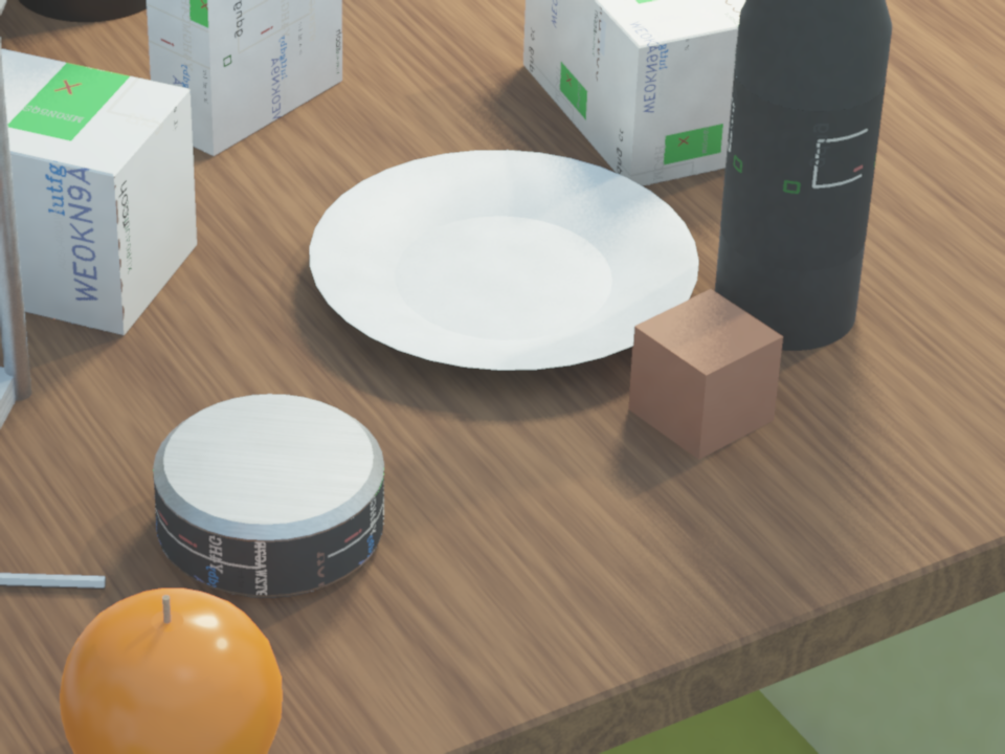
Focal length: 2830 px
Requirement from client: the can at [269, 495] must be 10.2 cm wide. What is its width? 8.3 cm
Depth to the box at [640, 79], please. 122.4 cm
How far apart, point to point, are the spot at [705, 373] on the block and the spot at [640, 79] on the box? 19.3 cm
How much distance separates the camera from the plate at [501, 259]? 120.4 cm
